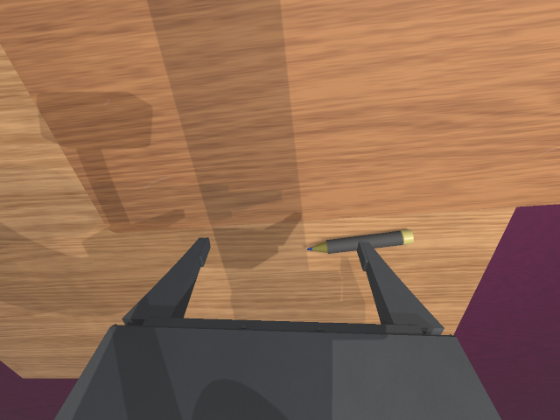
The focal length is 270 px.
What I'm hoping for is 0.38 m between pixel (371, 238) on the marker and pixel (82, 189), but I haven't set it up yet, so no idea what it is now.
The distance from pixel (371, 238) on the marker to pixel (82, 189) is 0.29 m.
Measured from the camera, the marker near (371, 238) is 0.27 m away.
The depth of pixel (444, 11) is 0.17 m.
